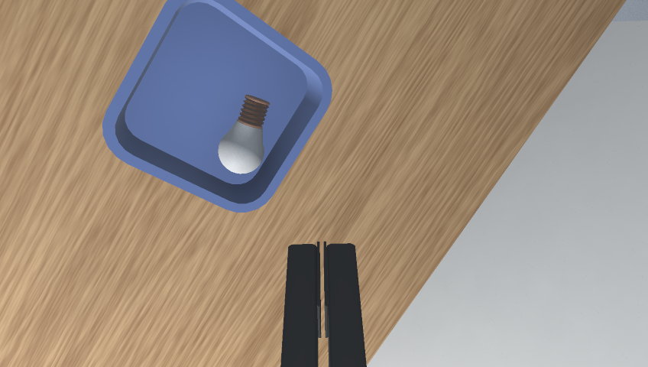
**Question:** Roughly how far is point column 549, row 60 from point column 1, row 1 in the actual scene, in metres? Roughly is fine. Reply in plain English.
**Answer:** That's roughly 0.38 m.

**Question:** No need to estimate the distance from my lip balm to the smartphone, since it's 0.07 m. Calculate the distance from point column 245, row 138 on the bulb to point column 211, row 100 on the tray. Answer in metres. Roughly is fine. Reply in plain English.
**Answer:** approx 0.04 m

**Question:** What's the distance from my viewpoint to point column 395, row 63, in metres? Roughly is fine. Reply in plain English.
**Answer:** Roughly 0.28 m from the viewpoint.

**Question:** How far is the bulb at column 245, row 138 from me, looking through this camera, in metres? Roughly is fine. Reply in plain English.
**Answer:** Maybe 0.24 m.

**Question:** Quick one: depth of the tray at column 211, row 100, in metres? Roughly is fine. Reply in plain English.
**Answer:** Close to 0.25 m.

